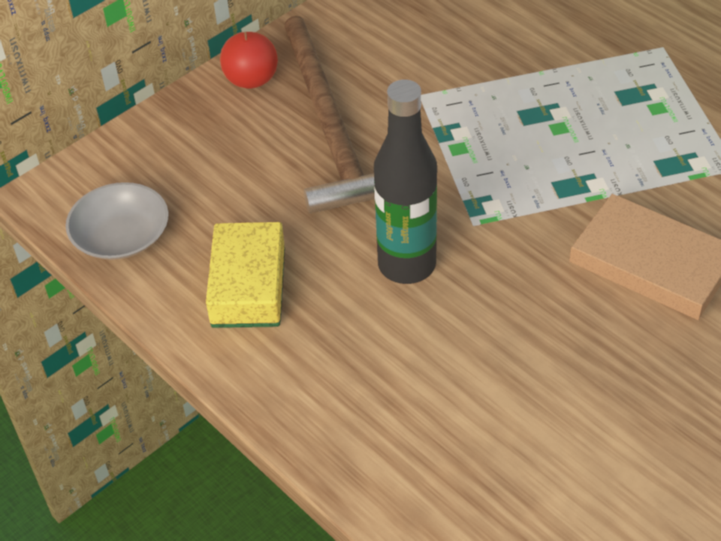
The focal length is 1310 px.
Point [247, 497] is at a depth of 2.21m.
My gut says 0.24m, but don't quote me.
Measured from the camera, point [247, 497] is 2.21m away.
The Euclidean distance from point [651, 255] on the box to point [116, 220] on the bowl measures 0.55m.
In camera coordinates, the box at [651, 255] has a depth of 1.3m.
